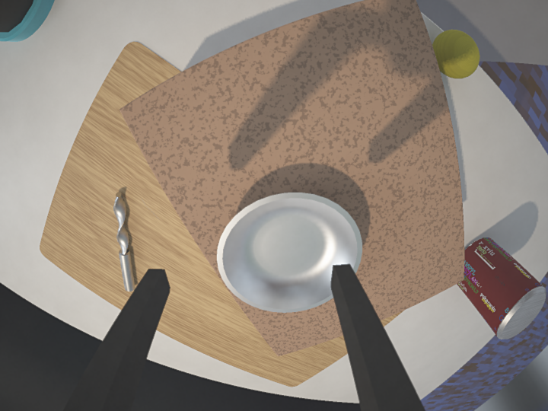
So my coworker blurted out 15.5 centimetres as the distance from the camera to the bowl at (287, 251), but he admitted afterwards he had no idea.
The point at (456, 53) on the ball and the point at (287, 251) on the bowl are 19.4 centimetres apart.
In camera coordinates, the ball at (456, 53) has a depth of 16.4 centimetres.
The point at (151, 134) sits 13.7 centimetres from the camera.
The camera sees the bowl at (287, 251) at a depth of 16.6 centimetres.
